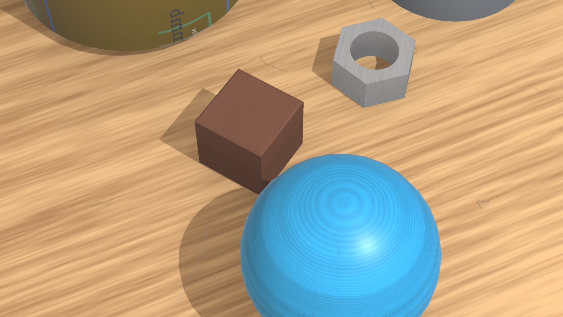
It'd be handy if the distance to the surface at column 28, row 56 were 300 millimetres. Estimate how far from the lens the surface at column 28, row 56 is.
380 millimetres.

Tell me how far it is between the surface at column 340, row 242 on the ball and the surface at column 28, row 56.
158 millimetres.

